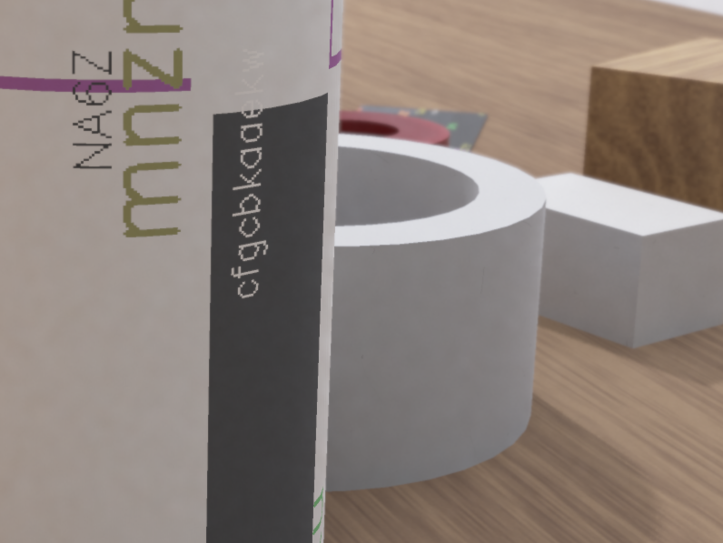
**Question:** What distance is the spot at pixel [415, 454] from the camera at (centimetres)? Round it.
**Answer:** 31 cm.

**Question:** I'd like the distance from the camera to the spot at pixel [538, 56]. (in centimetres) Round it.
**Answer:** 85 cm.

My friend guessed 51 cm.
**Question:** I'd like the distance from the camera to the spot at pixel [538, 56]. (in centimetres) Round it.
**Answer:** 85 cm.

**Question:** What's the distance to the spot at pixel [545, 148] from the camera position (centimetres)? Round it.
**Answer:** 62 cm.

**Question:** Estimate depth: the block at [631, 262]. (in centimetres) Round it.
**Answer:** 39 cm.

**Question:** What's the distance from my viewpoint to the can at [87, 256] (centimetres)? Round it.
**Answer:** 21 cm.

